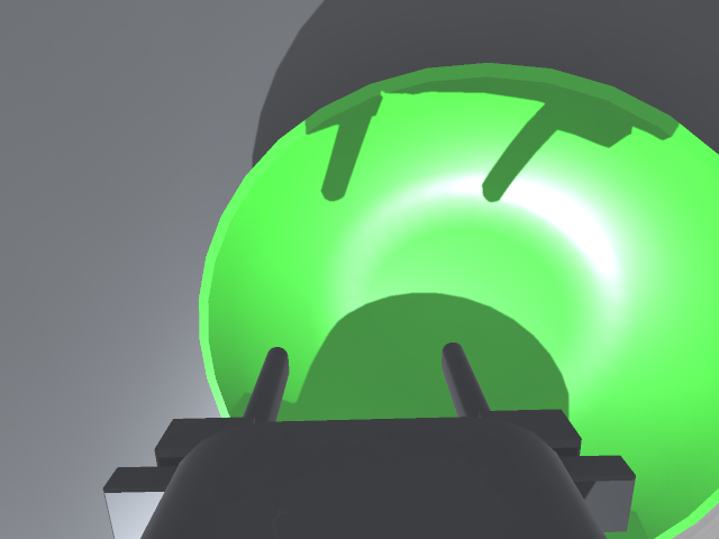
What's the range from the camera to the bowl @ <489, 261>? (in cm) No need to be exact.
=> Roughly 16 centimetres.
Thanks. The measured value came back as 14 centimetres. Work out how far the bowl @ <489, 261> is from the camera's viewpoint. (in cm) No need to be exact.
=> 14 centimetres.
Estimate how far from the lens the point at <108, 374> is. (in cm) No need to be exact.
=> Roughly 19 centimetres.
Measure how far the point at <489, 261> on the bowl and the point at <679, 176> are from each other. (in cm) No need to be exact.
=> Roughly 5 centimetres.
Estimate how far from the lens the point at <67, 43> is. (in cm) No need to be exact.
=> Roughly 15 centimetres.
